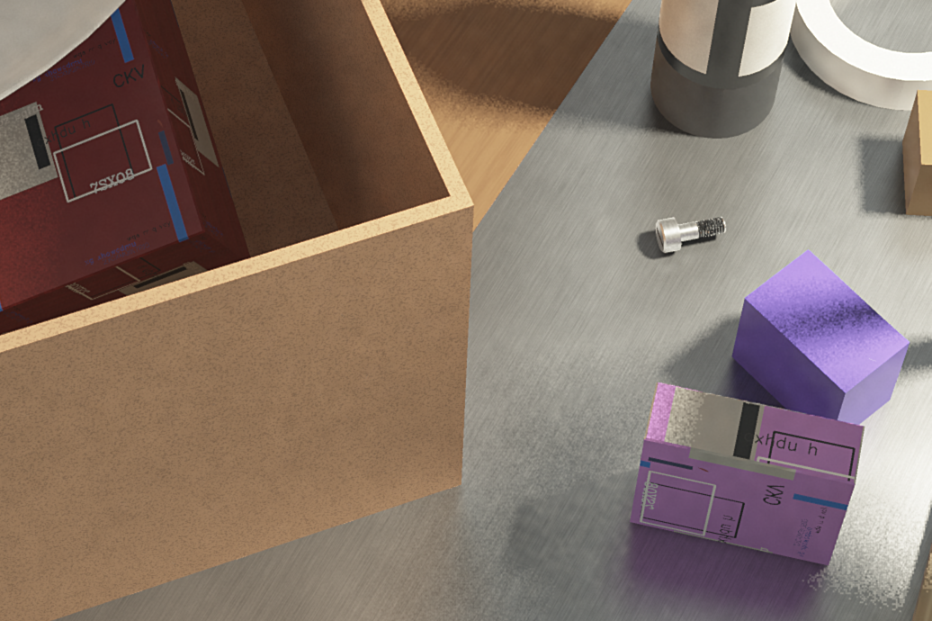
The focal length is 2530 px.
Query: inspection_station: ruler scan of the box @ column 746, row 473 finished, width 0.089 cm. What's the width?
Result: About 8.6 cm, going by the photo. Is 0.089 cm a typo?
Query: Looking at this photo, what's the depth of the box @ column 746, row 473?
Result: about 102.9 cm
